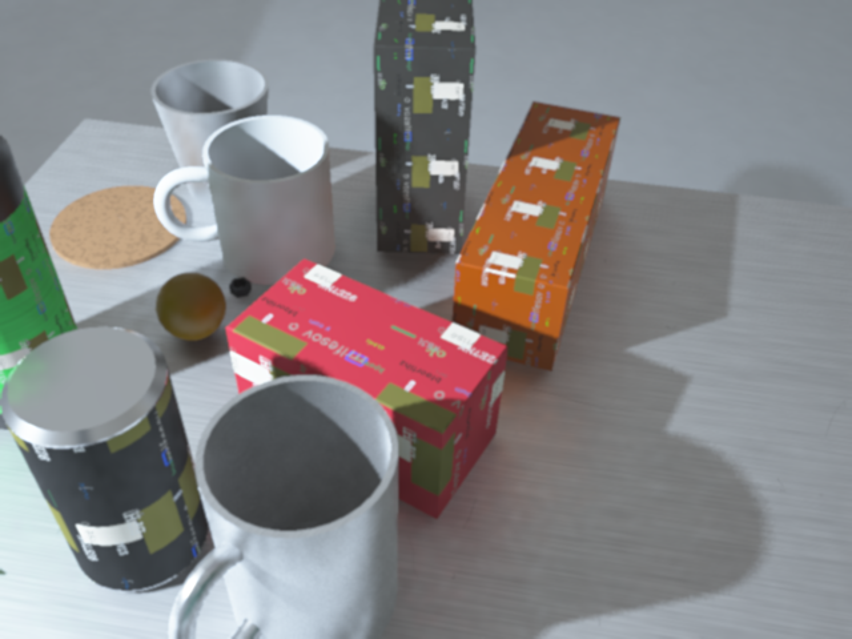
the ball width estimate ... 4 centimeters
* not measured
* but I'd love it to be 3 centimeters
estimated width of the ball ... 4 centimeters
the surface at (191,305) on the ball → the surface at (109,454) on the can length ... 18 centimeters
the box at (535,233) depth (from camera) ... 50 centimeters
